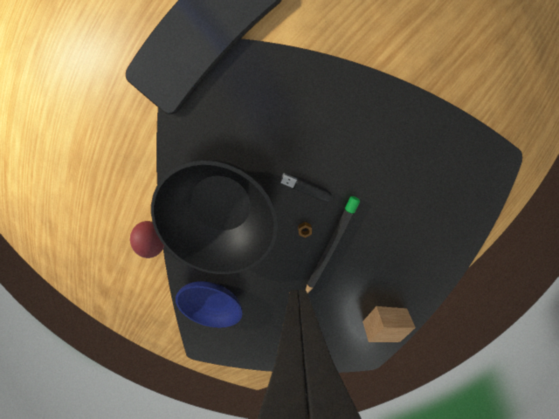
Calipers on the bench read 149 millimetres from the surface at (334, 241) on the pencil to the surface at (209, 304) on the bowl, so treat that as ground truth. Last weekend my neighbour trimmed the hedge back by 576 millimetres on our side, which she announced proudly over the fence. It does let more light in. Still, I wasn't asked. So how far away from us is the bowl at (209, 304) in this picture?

228 millimetres

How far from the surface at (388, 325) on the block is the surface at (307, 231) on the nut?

149 millimetres

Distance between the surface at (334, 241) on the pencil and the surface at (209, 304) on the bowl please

149 millimetres

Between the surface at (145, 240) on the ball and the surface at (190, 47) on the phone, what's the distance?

141 millimetres

